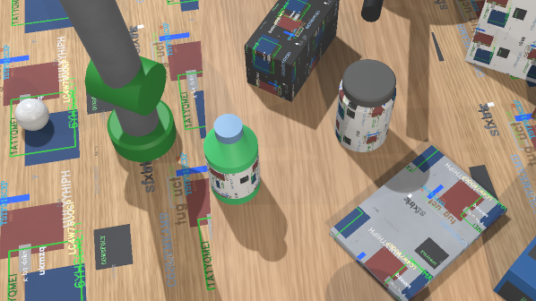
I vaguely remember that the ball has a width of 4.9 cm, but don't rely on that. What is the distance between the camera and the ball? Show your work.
Actual span ~ 3.8 cm
Edges: (15, 114), (48, 114)
Span in the image = 48 - 15 = 33 px
Focal length ~ 690 px
Distance = focal length * actual span / span in the image = 690 * 3.8 / 33 = 79.5 cm
